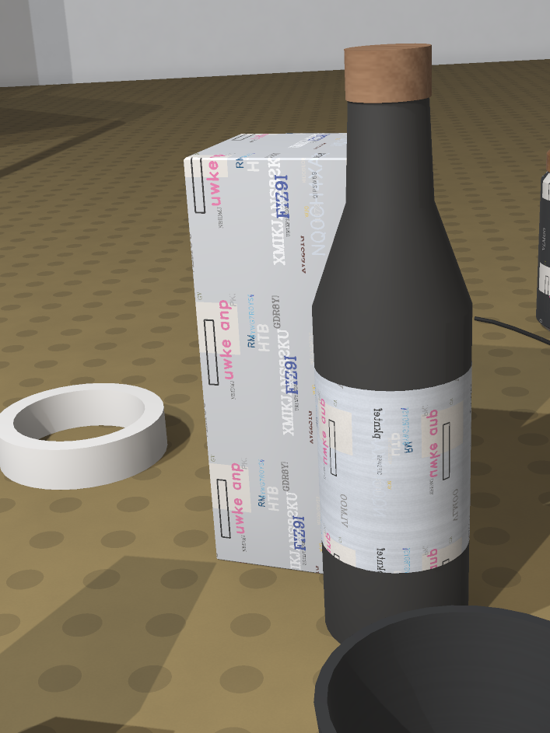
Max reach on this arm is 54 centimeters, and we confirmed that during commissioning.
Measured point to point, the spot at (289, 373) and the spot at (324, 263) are 5 centimeters apart.
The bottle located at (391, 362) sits 37 centimeters from the camera.
